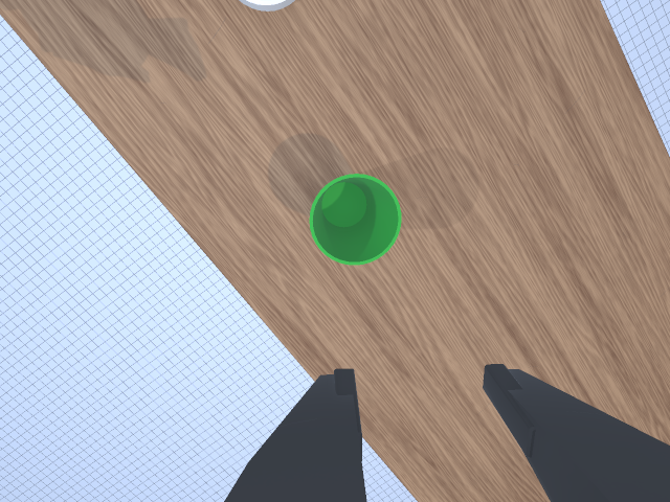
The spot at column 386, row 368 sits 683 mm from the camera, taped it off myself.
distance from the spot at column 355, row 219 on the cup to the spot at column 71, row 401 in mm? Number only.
2023
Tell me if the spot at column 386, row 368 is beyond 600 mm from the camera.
Yes.
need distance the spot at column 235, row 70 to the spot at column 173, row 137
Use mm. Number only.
129
